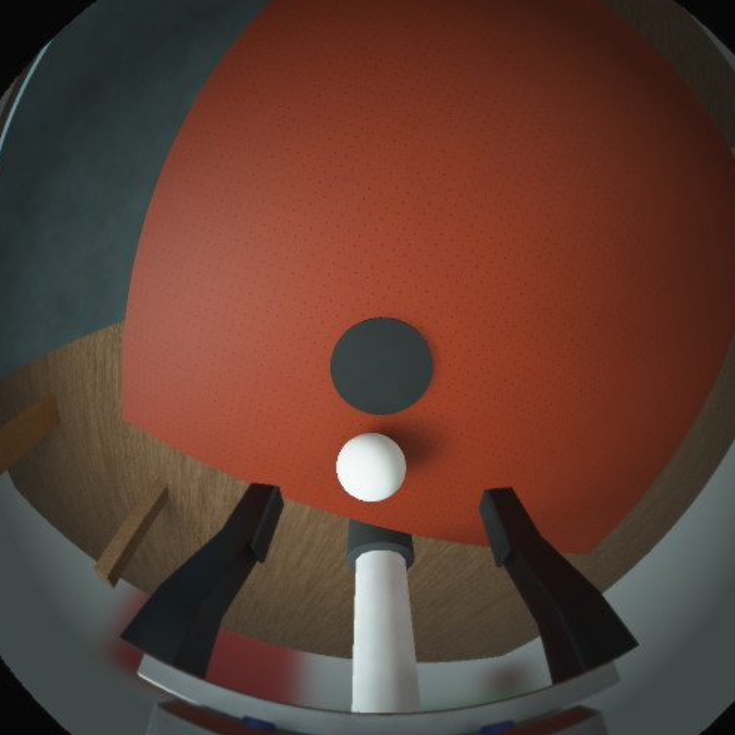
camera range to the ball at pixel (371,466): 22.4cm
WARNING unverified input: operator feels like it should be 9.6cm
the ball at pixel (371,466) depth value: 22.4cm
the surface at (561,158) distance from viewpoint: 17.9cm
